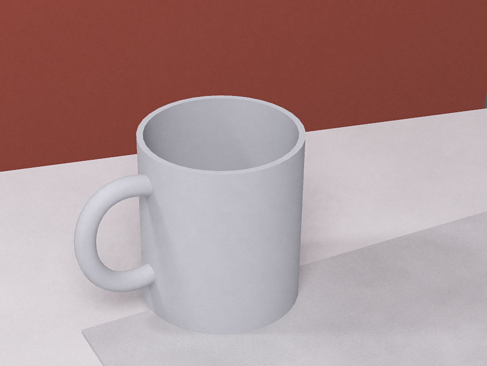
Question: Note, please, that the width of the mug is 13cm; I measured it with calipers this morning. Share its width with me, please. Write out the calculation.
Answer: Real size = 13.0 cm, as given
Answer: 13.0 cm
